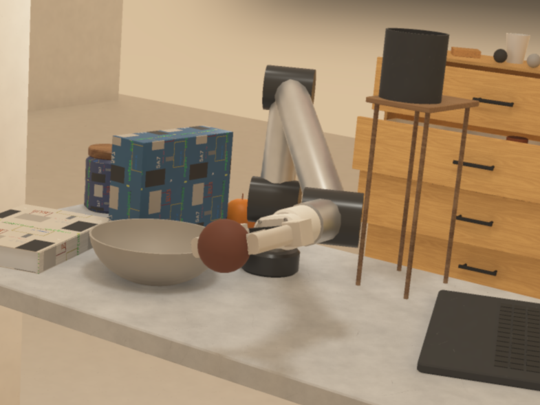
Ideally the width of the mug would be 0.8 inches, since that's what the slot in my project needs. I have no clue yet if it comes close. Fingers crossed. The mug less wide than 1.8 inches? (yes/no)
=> no
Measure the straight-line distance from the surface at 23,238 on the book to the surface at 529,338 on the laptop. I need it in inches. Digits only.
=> 28.7
